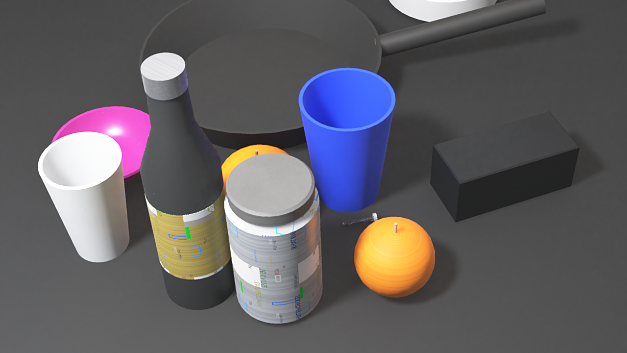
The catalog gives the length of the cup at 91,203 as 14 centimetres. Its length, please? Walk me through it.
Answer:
Physical size ≈ 14.0 cm, as given
No estimate is needed, so the answer is 14.0 cm.
